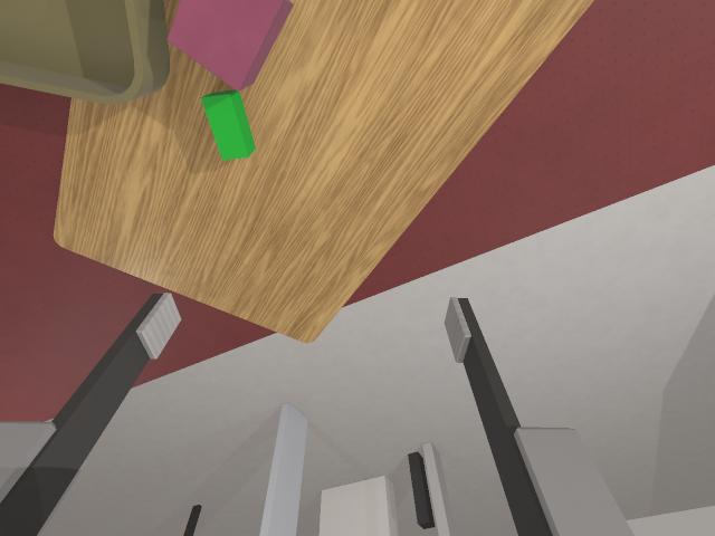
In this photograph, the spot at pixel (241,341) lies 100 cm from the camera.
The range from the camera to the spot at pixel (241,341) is 100 cm.
